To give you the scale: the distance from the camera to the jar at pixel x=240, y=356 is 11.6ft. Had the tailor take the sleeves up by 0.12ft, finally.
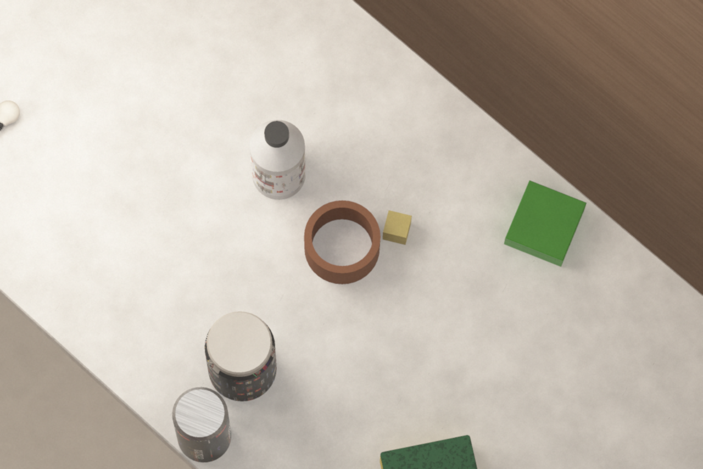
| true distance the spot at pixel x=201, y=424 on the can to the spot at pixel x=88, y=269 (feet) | 1.1 |
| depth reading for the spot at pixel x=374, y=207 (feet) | 12.3 |
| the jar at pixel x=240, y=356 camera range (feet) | 11.6 |
